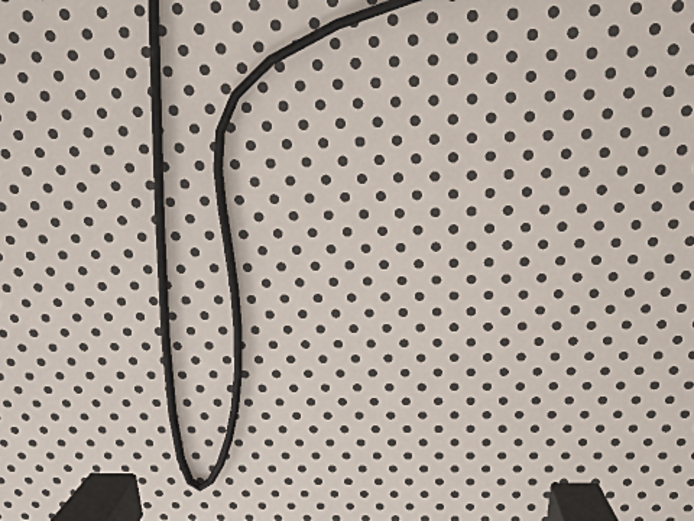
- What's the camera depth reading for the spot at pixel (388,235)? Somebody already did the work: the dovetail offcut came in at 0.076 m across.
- 0.191 m.
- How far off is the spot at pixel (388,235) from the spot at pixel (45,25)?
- 0.126 m.
